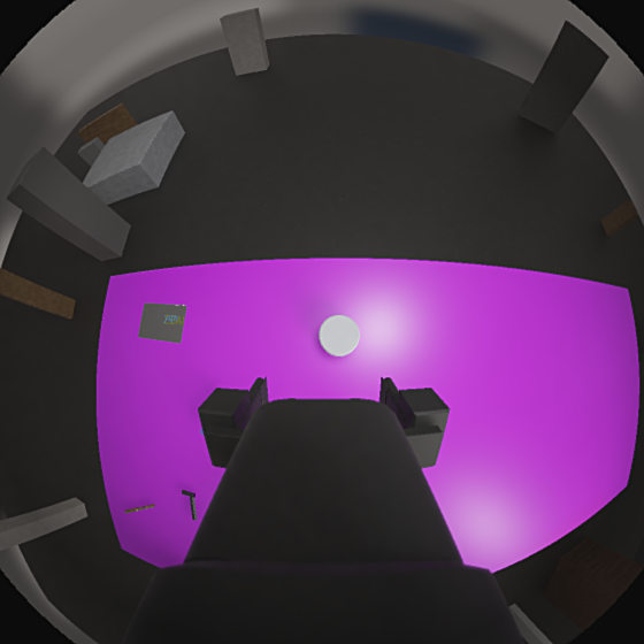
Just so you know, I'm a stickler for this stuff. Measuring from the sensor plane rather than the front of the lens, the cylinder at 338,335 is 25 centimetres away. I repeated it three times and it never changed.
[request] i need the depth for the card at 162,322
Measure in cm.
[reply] ~28 centimetres
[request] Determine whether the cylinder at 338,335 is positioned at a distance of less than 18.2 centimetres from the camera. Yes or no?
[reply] no
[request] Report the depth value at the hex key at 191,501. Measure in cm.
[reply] ~22.5 centimetres
